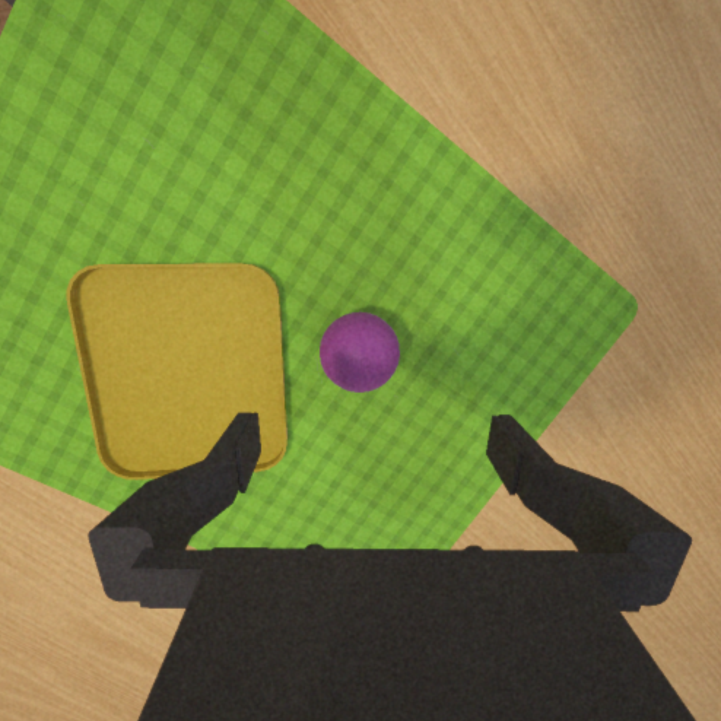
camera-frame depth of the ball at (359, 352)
0.23 metres
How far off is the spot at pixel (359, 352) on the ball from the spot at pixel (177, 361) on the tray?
0.14 metres
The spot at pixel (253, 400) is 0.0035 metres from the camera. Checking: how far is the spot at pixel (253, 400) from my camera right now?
It looks closer to 0.28 metres, so I'd double-check that 0.0035 metres.
